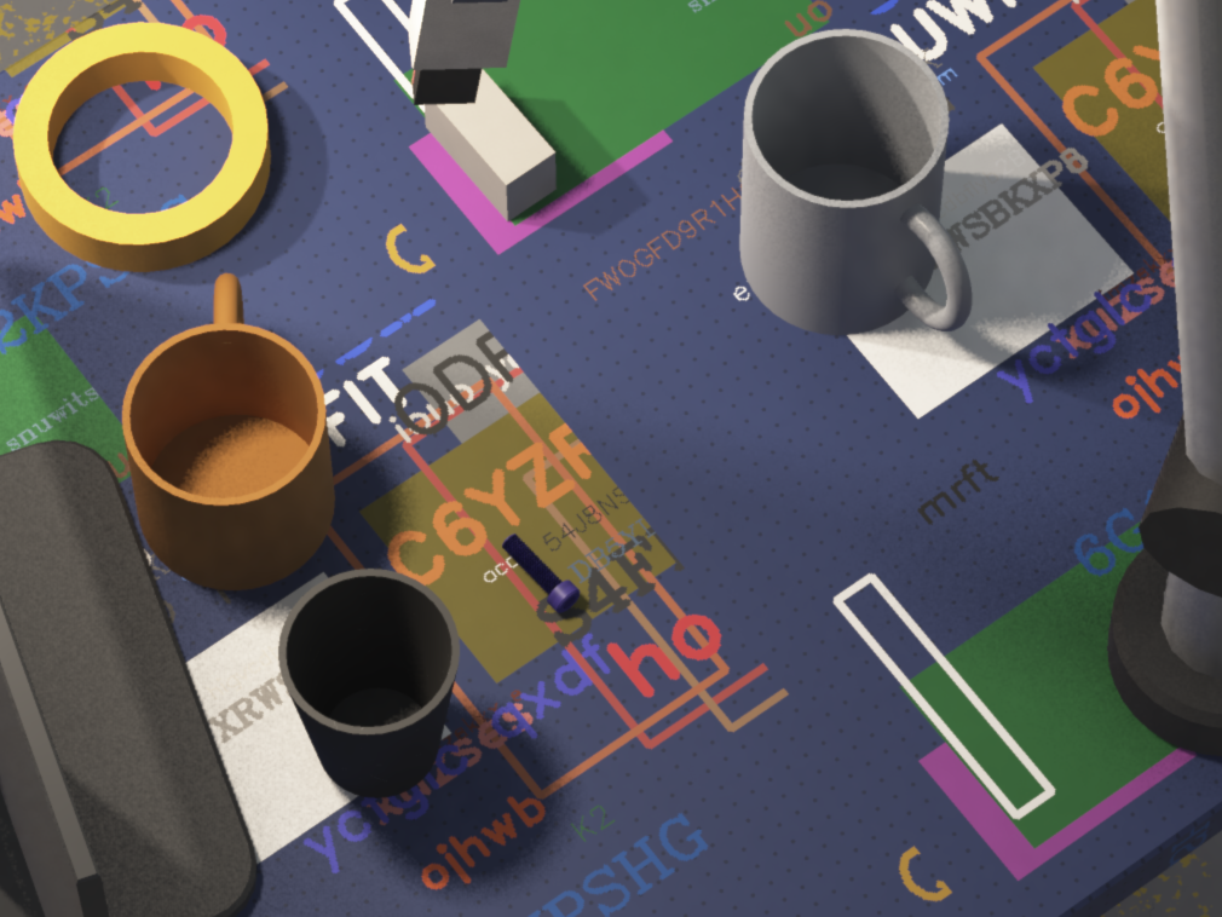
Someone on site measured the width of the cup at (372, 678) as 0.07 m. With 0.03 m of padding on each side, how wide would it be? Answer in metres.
0.13 m.
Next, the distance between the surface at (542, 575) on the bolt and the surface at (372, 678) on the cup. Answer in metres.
Roughly 0.08 m.
